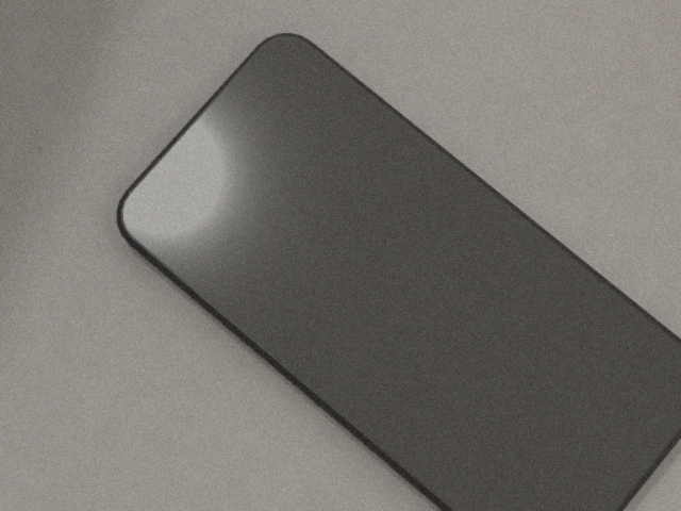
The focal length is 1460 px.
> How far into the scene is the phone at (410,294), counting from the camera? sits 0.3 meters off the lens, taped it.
0.3 meters
